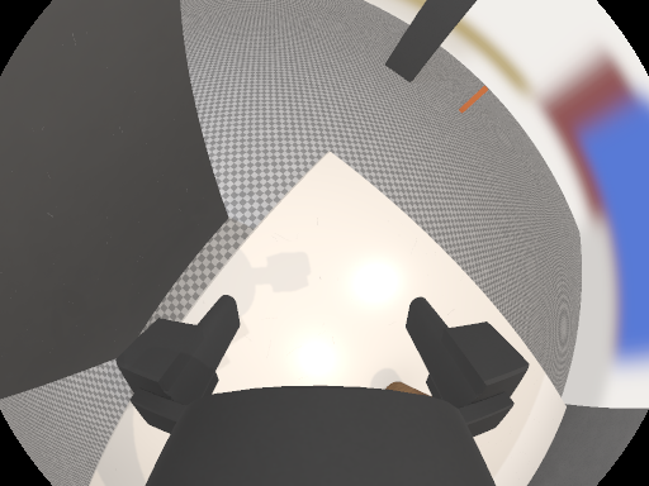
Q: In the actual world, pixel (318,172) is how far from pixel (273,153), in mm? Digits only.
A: 985
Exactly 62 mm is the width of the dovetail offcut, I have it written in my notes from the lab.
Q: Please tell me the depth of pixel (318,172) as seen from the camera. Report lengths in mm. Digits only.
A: 231
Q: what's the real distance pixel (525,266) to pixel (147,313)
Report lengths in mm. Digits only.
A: 2773
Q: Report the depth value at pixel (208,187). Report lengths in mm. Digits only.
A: 621
